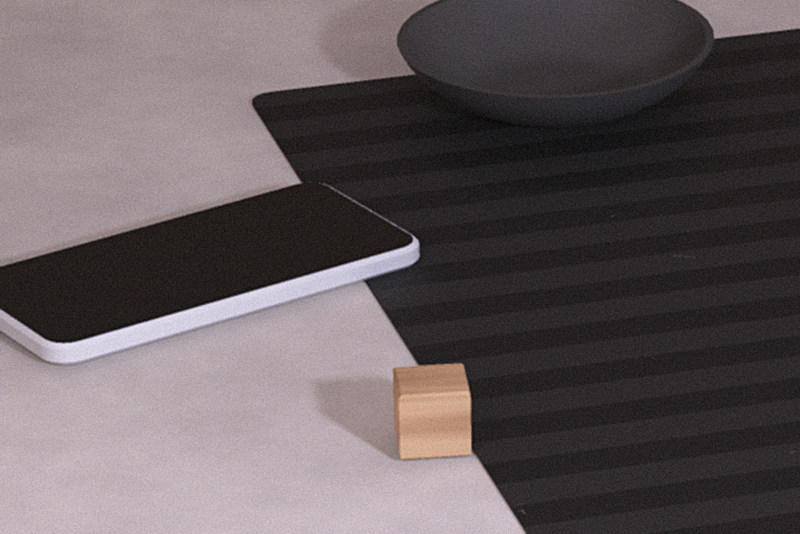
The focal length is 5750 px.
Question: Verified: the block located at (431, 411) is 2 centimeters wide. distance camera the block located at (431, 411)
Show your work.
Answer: Real size ≈ 2.0 cm (your figure)
Endpoints: (394, 413), (469, 409)
Size in pixels = √((469 - 394)² + (413 - 409)²) = 75 px
Depth = focal length · real size / size in pixels = 5750 · 2.0 / 75 = 153.3 cm
